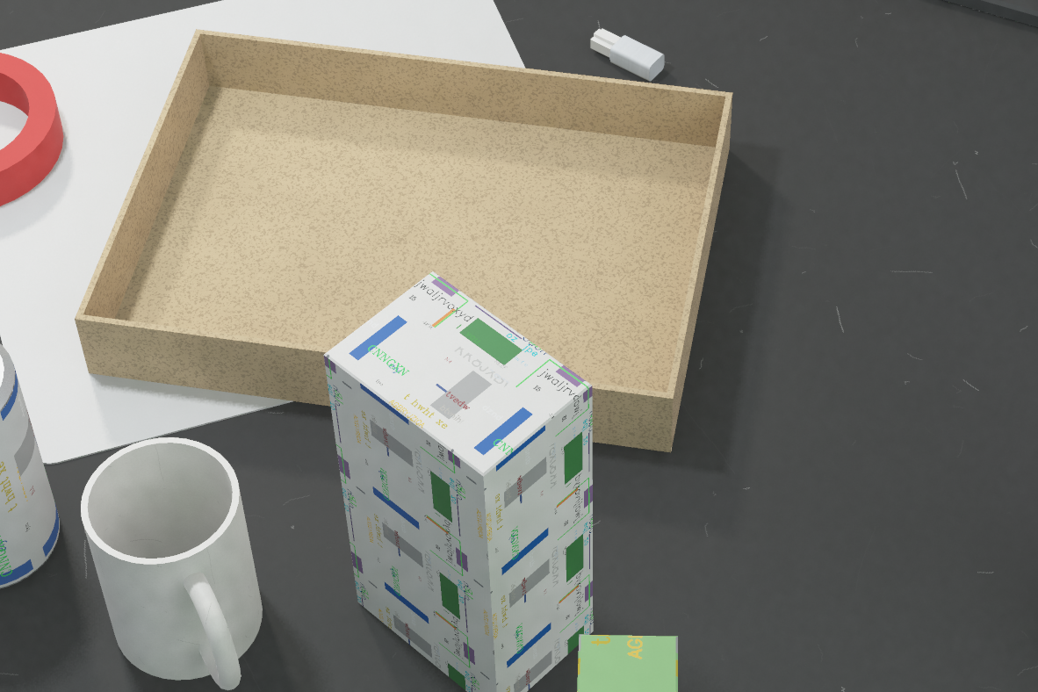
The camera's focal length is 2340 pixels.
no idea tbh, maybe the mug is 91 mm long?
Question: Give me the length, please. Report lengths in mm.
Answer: 113 mm

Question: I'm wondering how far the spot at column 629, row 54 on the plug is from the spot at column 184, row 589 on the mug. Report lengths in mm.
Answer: 456 mm

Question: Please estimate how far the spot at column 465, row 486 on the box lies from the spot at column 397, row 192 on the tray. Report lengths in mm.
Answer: 363 mm

